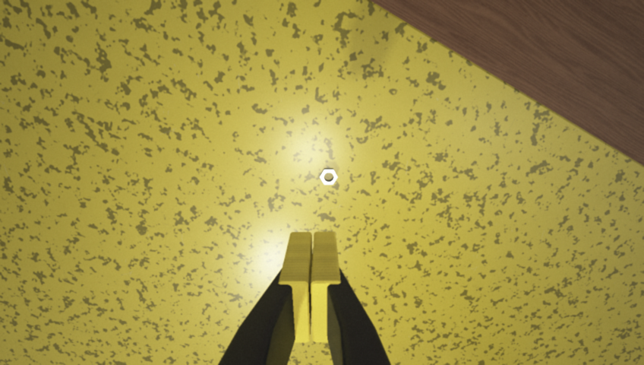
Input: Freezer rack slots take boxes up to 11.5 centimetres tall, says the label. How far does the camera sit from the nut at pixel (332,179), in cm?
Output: roughly 20.3 centimetres
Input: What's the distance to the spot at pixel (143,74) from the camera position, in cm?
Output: roughly 18.1 centimetres
